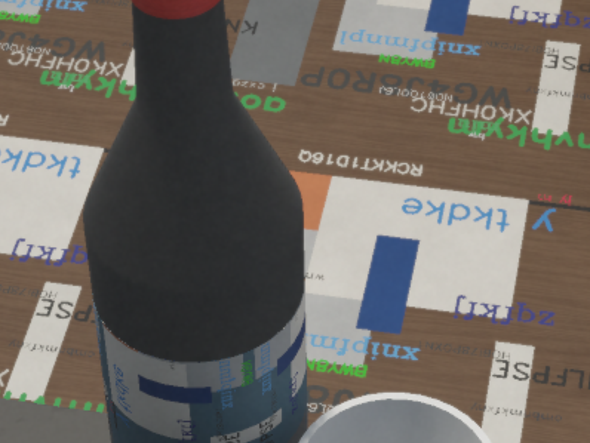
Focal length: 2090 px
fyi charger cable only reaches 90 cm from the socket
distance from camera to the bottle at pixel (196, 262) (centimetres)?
69.1 cm.
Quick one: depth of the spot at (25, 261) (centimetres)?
186.5 cm.
